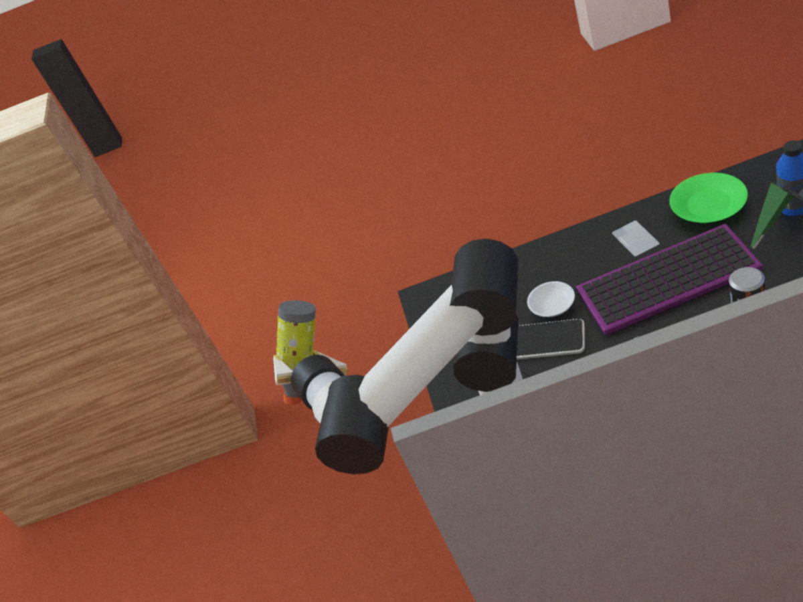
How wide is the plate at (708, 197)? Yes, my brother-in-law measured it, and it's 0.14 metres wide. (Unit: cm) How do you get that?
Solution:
Actual size: about 14.0 cm (from the question)
So the width is 14.0 cm.
